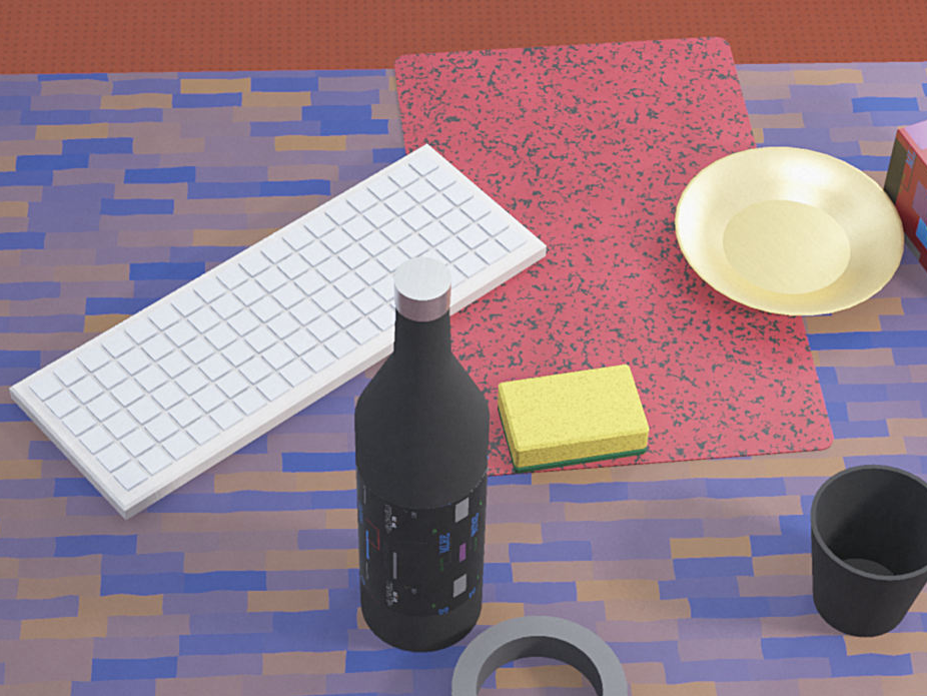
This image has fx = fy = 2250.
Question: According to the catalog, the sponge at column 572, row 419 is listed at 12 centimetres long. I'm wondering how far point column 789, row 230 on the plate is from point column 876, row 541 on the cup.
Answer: 37 centimetres.

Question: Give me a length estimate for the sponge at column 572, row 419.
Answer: 12 centimetres.

